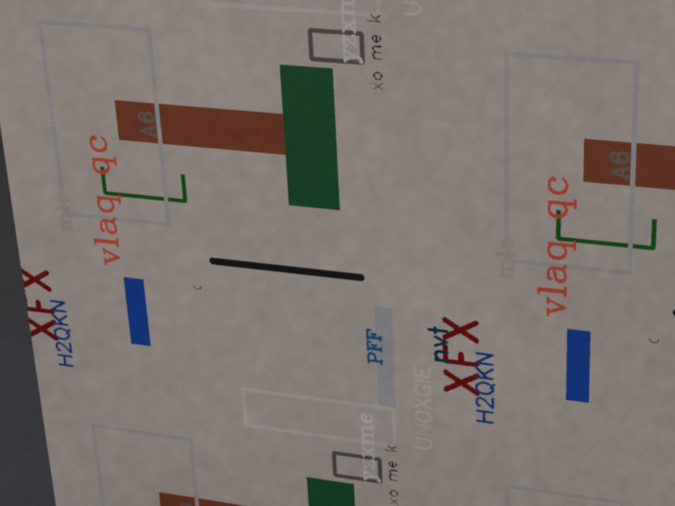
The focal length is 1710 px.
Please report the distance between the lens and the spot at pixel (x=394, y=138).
36.5 centimeters
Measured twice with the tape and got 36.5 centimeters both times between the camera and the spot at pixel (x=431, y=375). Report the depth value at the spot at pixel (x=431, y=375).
36.5 centimeters
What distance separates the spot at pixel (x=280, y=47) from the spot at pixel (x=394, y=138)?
2.9 centimeters
